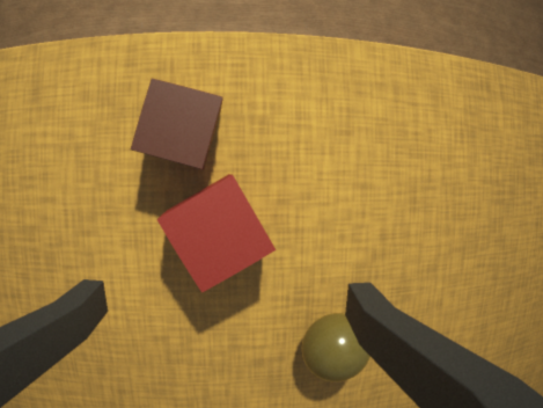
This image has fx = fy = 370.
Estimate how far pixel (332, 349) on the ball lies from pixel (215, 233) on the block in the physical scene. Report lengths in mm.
approximately 121 mm
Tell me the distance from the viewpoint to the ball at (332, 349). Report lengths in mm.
approximately 251 mm
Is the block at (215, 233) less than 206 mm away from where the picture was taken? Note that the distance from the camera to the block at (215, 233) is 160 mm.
yep
